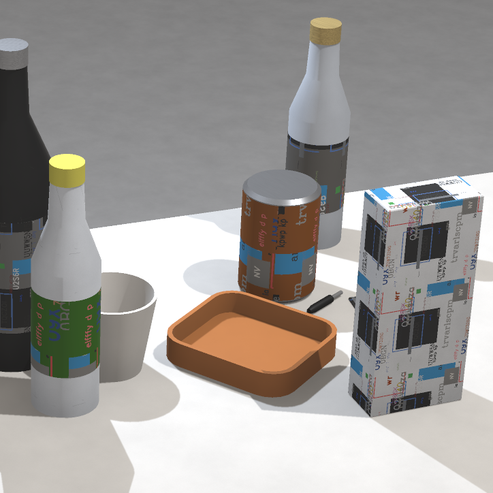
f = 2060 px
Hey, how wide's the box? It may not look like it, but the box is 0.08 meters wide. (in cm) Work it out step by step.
Real size = 8.0 cm (given)
Answer: 8.0 cm
